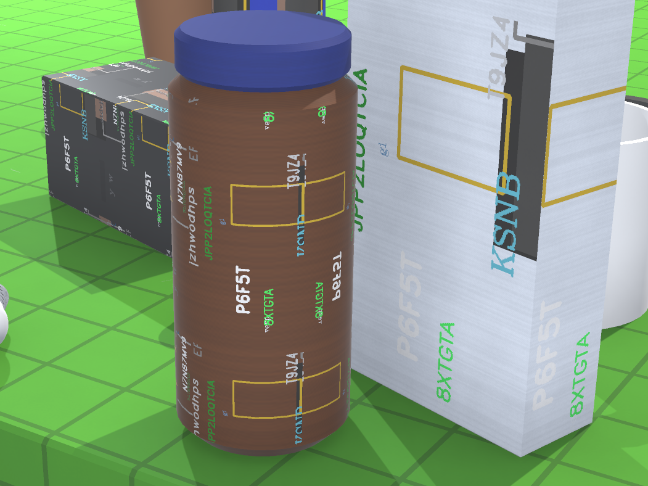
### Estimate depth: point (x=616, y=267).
0.557m

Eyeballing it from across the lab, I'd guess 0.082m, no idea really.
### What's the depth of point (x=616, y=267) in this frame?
0.557m

